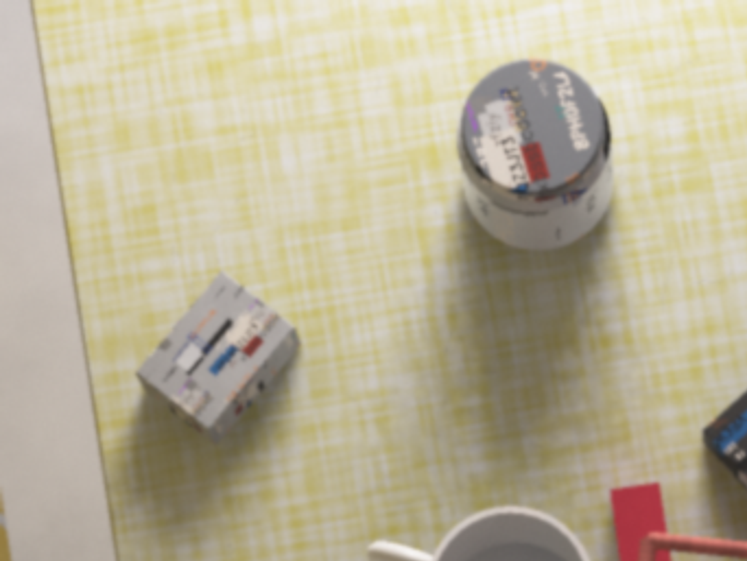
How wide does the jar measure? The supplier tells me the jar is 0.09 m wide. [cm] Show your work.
Actual size = 9.0 cm (given)
There's nothing to calculate: the width is 9.0 cm.
